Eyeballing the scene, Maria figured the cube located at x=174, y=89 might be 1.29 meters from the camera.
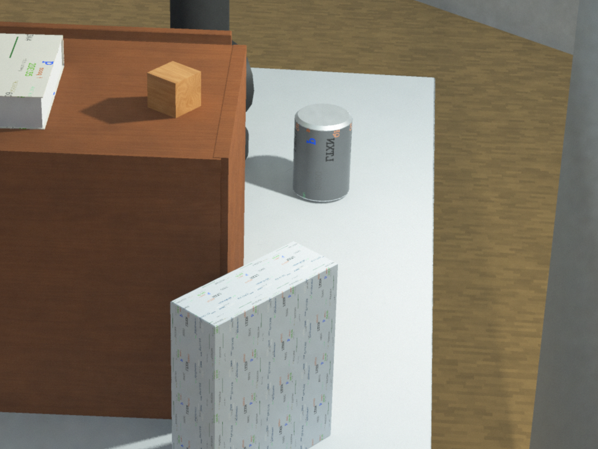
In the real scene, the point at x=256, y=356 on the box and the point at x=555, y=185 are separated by 2.66 meters, point to point.
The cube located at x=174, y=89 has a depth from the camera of 1.76 meters.
